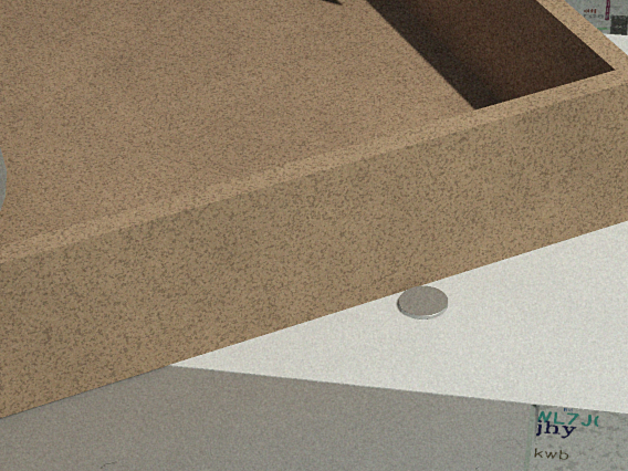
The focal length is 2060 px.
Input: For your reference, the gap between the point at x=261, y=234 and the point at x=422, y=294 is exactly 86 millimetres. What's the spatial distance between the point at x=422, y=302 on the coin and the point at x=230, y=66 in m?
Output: I get 0.217 m.
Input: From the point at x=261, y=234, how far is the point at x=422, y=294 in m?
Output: That's given as 0.086 m.
